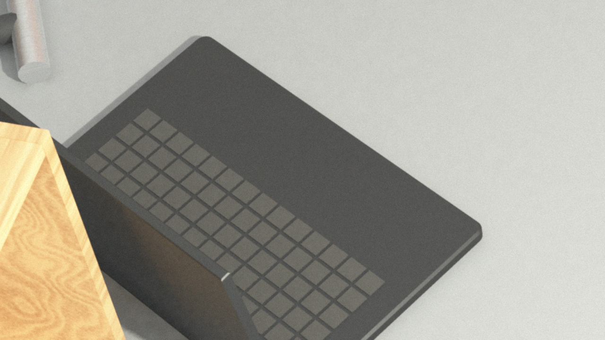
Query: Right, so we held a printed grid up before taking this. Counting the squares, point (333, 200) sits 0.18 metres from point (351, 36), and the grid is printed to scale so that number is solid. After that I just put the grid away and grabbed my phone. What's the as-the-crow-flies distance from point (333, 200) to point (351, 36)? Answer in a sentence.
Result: As the crow flies, point (333, 200) to point (351, 36) is 0.18 metres.
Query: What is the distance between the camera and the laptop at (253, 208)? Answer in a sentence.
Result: The distance between the lens and the laptop at (253, 208) is 1.84 metres.
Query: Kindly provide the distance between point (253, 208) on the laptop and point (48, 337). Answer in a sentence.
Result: Measured in 3D, the distance from point (253, 208) on the laptop to point (48, 337) is 0.2 metres.
